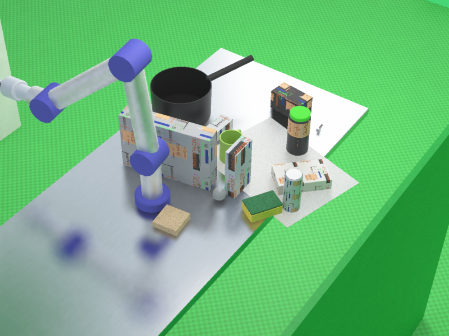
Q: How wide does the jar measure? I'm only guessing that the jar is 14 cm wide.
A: 7 cm
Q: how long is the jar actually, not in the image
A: 16 cm
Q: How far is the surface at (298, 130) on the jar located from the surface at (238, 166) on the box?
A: 26 cm
